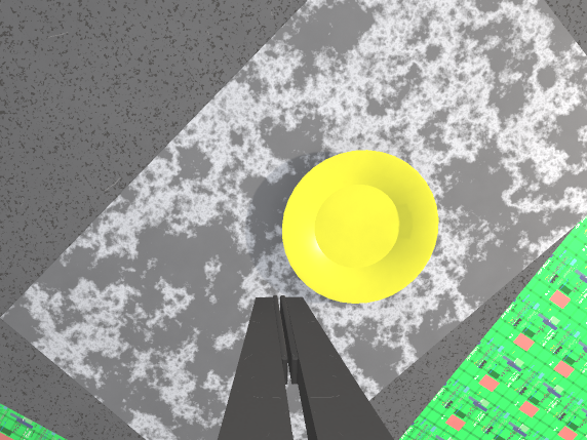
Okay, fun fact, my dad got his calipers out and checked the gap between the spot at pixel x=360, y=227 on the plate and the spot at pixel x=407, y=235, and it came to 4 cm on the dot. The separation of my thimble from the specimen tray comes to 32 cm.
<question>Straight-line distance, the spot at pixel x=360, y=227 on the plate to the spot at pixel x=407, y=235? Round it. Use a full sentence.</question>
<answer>The Euclidean distance from the spot at pixel x=360, y=227 on the plate to the spot at pixel x=407, y=235 measures 4 cm.</answer>
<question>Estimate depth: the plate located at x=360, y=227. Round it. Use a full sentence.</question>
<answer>The range from the camera to the plate located at x=360, y=227 is 32 cm.</answer>
